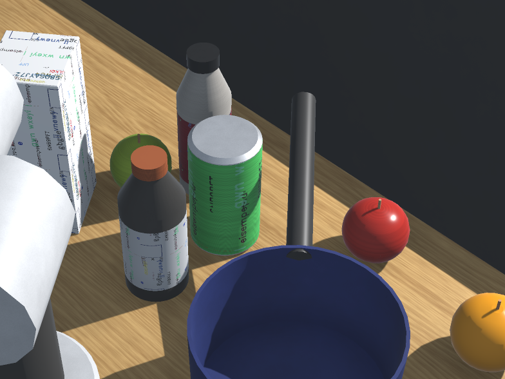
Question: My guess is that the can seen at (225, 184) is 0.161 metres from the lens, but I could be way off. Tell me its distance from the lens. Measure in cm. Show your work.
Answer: Actual size: about 13.2 cm
Opposite edges: (225, 115), (225, 255)
Apparent size = 255 - 115 = 140 px
Focal length: about 1040 px
Depth = focal length * actual size / apparent size = 1040 * 13.2 / 140 = 98.1 cm
